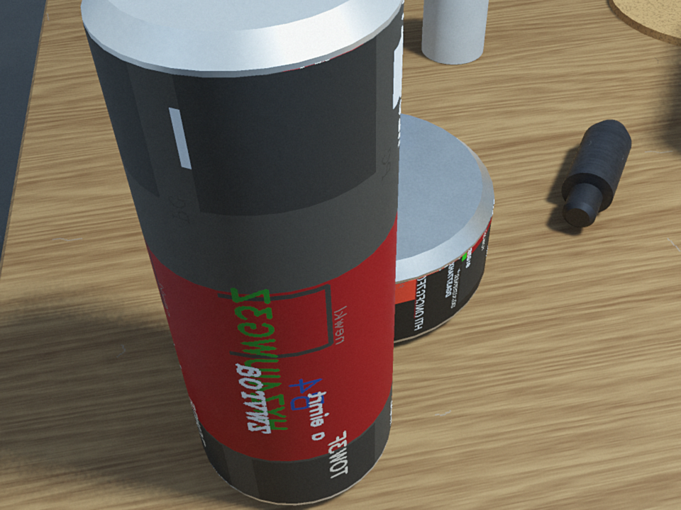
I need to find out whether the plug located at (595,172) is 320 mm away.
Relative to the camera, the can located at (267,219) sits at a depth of 129 mm.
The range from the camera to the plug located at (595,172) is 268 mm.
